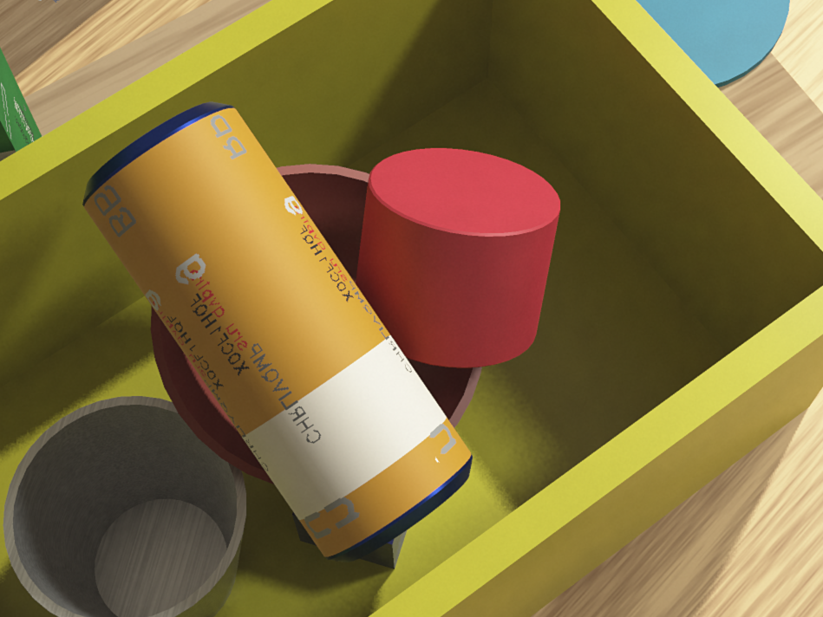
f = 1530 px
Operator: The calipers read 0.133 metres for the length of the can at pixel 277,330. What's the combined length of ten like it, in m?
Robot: 1.33 metres
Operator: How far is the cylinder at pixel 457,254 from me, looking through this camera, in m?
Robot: Approx. 0.448 metres
